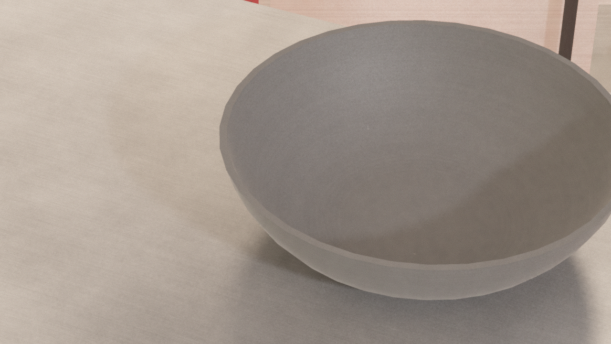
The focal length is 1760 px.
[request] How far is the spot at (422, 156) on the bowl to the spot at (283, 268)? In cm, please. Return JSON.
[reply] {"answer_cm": 8.8}
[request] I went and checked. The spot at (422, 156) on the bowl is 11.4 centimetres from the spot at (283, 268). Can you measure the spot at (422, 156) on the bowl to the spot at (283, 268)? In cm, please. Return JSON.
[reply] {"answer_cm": 11.4}
